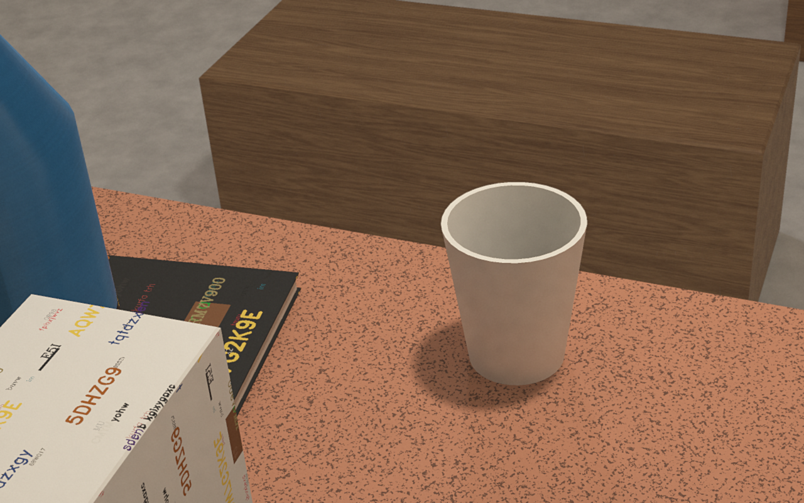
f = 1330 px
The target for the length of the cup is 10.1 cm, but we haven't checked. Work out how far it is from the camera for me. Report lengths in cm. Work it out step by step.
True size ≈ 10.3 cm
Endpoints: (488, 379), (520, 182)
Apparent size = √((520 − 488)² + (379 − 182)²) = 200 px
Distance from the camera = focal length × true size / apparent size = 1330 × 10.3 / 200 = 68.5 cm
